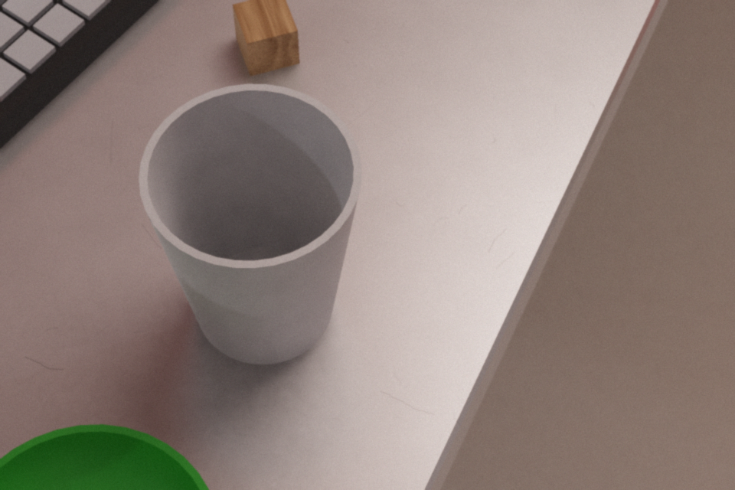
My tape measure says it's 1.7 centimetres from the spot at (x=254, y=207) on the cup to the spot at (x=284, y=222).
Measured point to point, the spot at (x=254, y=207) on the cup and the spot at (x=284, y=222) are 1.7 centimetres apart.
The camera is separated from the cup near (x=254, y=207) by 75.6 centimetres.
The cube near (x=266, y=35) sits 82 centimetres from the camera.
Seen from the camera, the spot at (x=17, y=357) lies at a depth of 75.2 centimetres.
